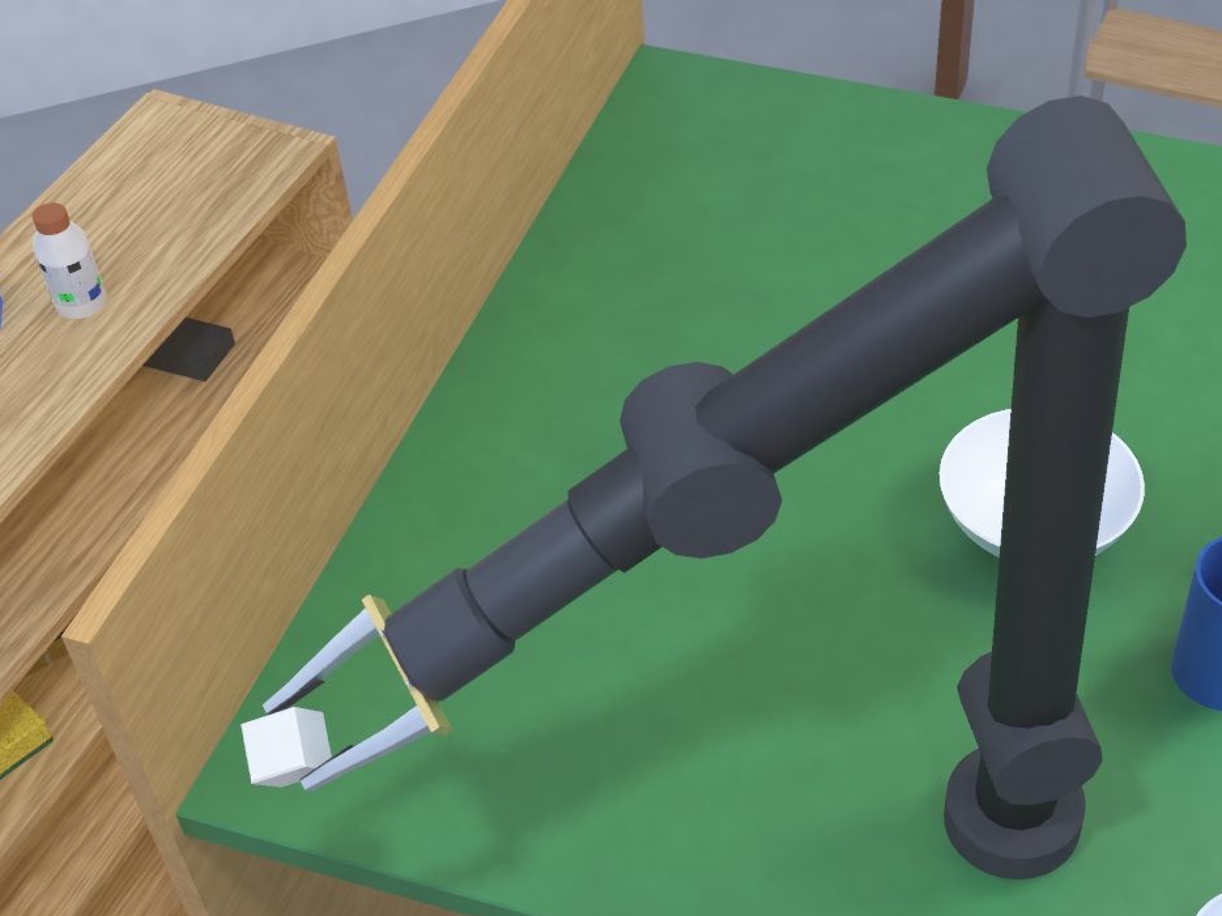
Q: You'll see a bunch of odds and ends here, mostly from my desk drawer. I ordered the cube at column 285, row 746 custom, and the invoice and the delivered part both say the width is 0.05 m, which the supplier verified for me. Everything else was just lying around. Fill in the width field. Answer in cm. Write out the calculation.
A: Actual size = 5.0 cm (from the question)
Answer: 5.0 cm
